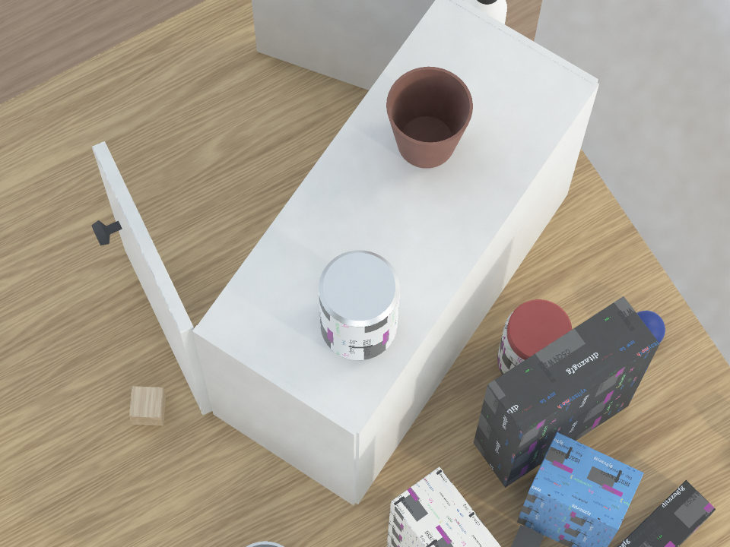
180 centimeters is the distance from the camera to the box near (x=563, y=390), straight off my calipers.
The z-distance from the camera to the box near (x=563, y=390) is 180 centimeters.
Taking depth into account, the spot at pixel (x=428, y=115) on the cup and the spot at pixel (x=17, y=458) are 59 centimeters apart.
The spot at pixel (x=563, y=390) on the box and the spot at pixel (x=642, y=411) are 25 centimeters apart.
